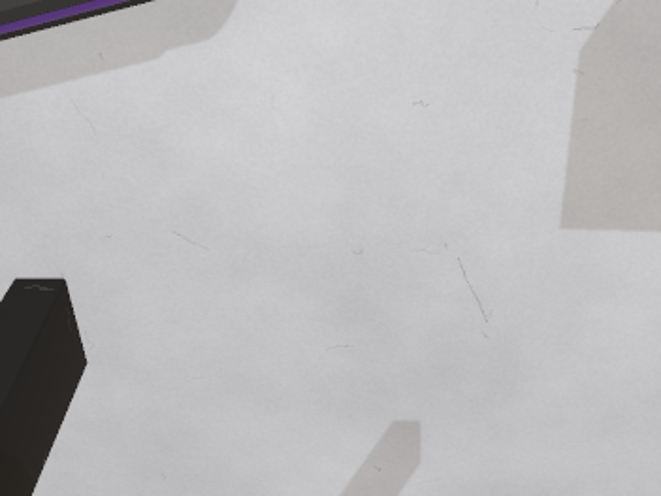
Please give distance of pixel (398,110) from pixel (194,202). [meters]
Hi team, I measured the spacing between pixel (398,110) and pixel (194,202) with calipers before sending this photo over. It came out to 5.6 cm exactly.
0.056
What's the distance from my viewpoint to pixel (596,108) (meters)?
0.214
